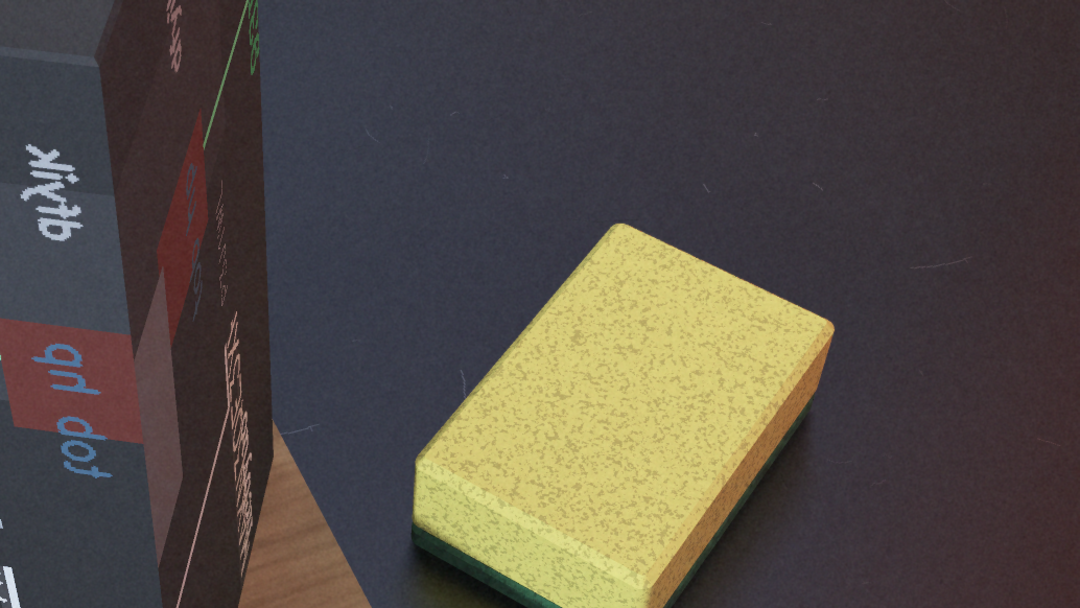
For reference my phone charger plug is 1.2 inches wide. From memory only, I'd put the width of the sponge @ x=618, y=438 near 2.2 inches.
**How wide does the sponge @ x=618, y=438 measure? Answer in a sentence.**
I'd estimate 2.4 inches.

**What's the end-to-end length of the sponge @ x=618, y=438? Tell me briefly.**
Maybe 3.6 inches.

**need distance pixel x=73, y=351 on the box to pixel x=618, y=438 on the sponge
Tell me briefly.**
About 6.5 inches, straight-line.

